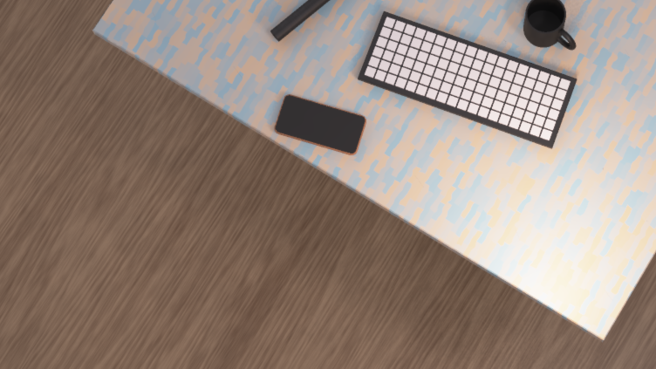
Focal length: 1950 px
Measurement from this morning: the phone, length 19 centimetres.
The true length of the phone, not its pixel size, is 19 centimetres.
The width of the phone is 9 centimetres.
